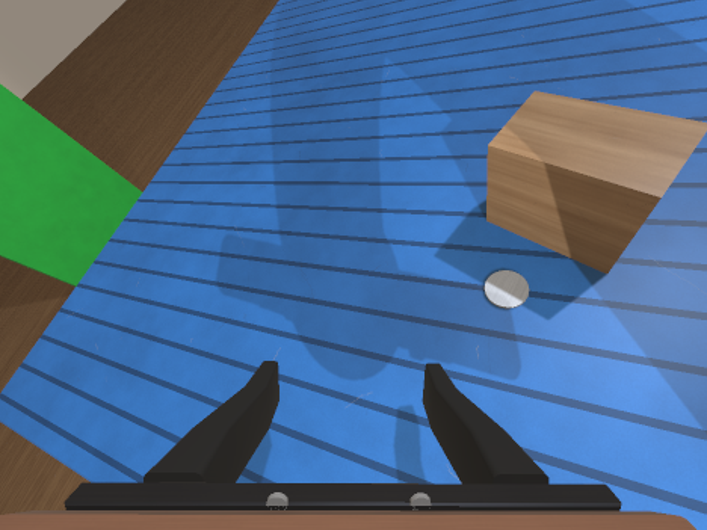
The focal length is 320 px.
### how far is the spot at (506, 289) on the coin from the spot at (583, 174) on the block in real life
Close to 6.9cm.

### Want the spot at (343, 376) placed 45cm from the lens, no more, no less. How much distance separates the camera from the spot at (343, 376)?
Approximately 18.3cm.

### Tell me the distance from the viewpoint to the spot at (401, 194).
23.5cm, roughly.

